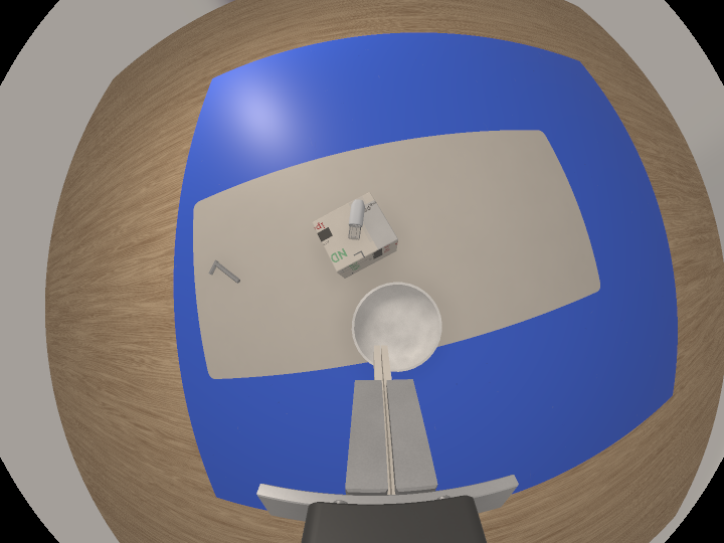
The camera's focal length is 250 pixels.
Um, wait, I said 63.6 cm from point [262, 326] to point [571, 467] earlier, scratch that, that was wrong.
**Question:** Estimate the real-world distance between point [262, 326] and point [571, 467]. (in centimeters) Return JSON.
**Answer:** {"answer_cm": 59.7}

